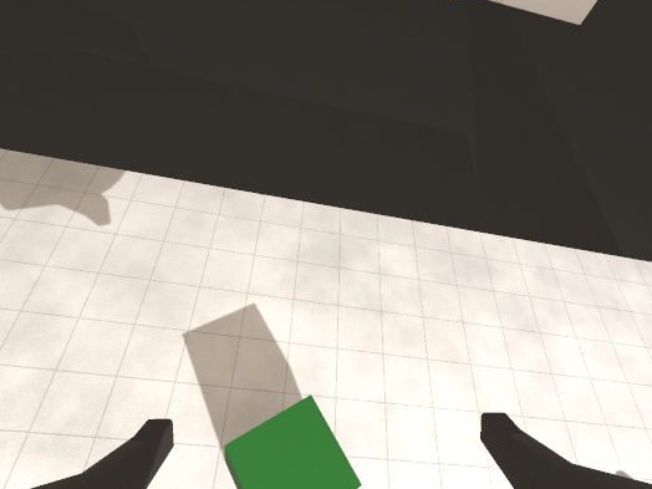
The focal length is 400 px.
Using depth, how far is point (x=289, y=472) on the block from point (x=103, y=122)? roughly 48.6 inches
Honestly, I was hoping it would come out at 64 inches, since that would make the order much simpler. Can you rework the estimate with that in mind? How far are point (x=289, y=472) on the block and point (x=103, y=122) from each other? roughly 48.6 inches
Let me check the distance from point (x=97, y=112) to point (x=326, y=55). roughly 34.6 inches
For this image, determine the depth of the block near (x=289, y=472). roughly 6.2 inches
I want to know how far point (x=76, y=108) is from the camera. roughly 45 inches
